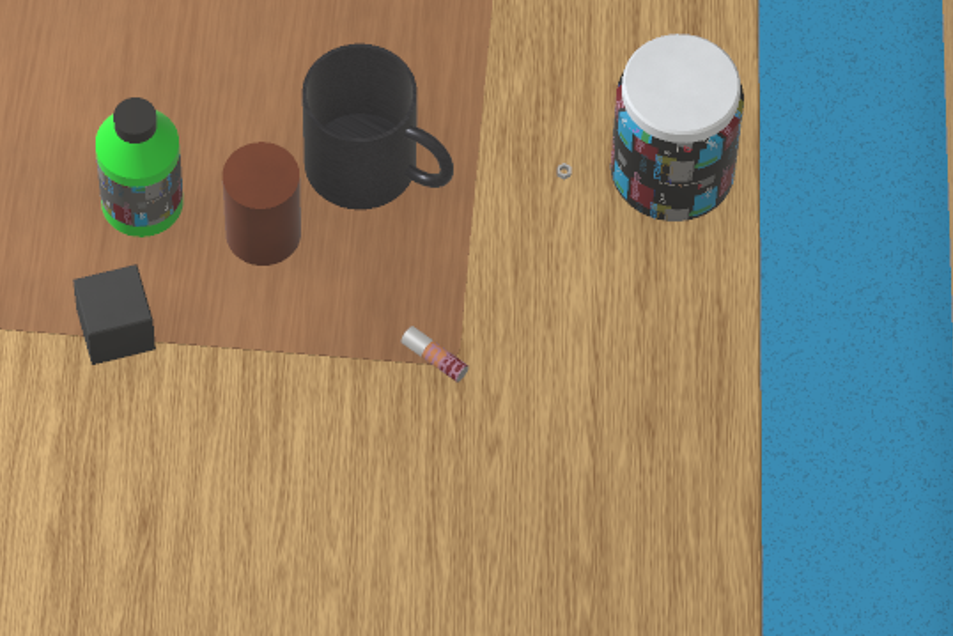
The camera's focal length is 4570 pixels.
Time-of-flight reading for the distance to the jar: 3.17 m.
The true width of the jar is 0.09 m.
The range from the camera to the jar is 3.17 m.
